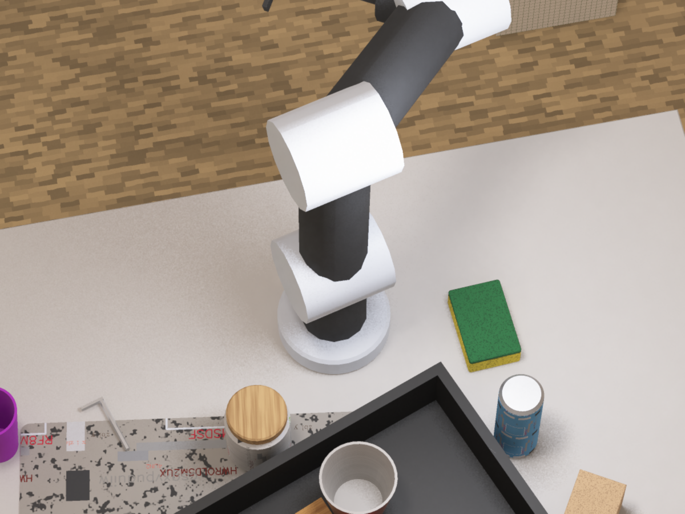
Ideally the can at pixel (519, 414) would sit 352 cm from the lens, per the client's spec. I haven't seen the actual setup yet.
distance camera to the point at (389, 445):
308 cm
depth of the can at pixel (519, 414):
296 cm
